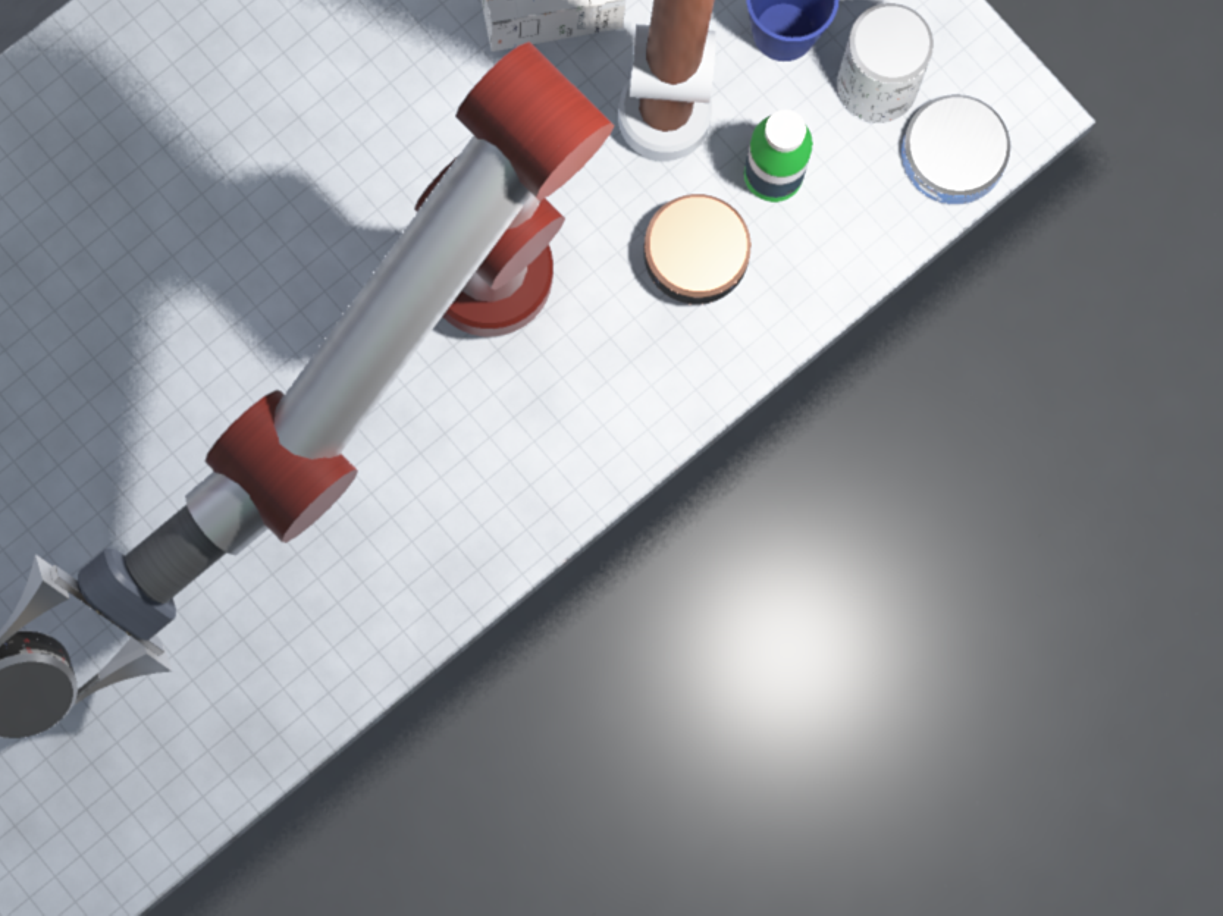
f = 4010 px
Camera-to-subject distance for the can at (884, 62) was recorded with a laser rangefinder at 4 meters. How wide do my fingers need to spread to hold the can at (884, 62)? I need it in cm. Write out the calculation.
Distance = 400.0 cm (as stated)
Edges: (846, 50), (924, 76)
Span in the image = √((924 - 846)² + (76 - 50)²) = 82 px
Real span = distance · span in the image / focal length = 400.0 · 82 / 4010 = 8.2 cm
